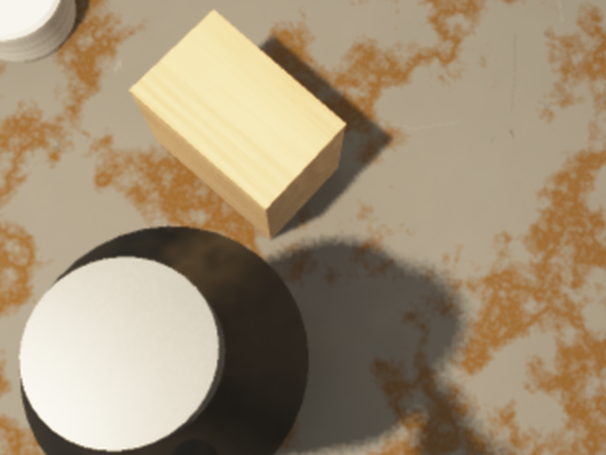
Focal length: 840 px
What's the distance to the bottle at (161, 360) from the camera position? That's 13.7 cm.
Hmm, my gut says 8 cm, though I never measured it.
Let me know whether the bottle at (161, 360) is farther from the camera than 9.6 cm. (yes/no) yes
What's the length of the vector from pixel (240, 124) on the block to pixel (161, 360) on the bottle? roughly 13.5 cm
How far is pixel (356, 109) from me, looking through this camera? Its depth is about 31.8 cm.
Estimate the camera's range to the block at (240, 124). 26.2 cm, roughly.
